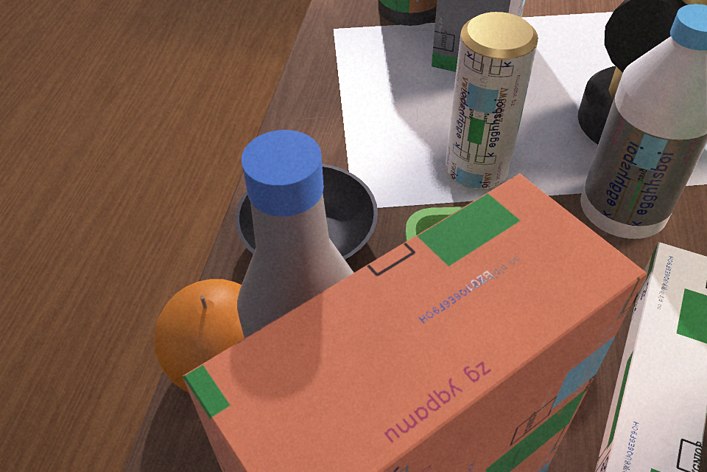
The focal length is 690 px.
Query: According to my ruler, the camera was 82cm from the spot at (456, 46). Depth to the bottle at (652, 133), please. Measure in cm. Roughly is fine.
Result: 58cm
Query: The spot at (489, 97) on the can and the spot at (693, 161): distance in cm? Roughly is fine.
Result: 19cm
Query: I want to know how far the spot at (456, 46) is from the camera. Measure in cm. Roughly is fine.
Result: 82cm
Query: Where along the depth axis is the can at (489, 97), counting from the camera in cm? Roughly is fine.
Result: 62cm
